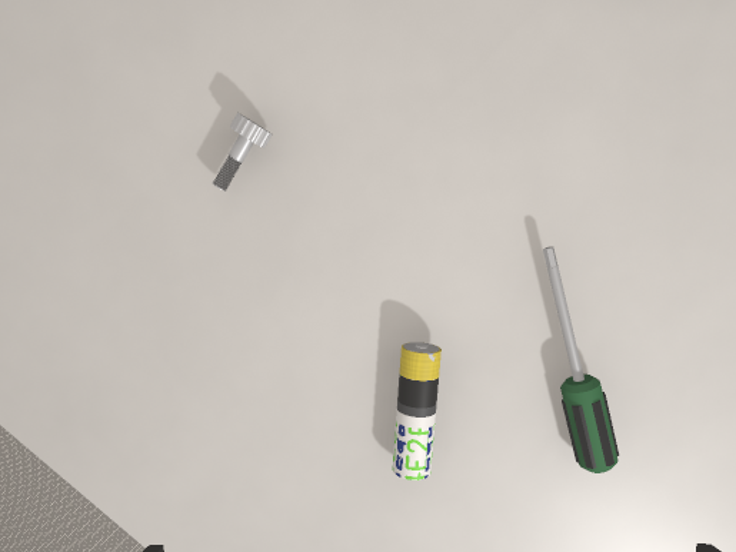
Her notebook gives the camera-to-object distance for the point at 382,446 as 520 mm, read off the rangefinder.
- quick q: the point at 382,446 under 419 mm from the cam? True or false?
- false
